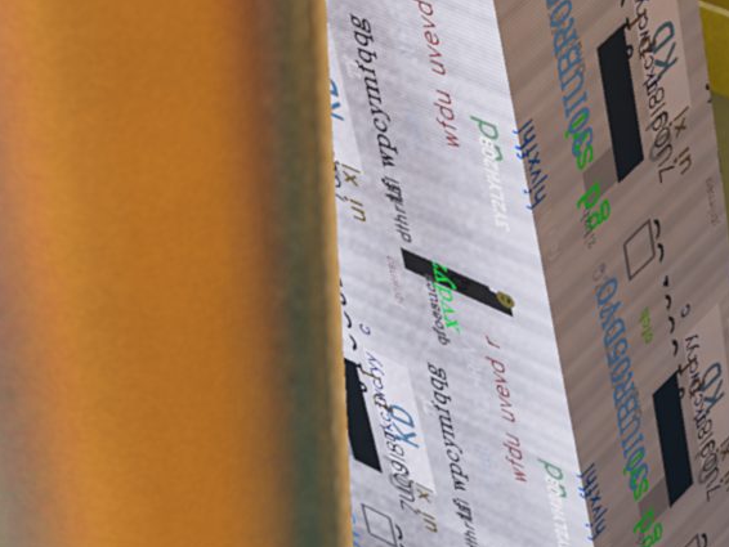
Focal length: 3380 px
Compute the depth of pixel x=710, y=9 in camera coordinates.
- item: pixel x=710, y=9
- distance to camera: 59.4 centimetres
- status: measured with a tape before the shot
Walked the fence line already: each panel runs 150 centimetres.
59.4 centimetres

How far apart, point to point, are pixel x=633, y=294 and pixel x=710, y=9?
17.8 centimetres

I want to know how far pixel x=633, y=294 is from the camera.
42.5 centimetres

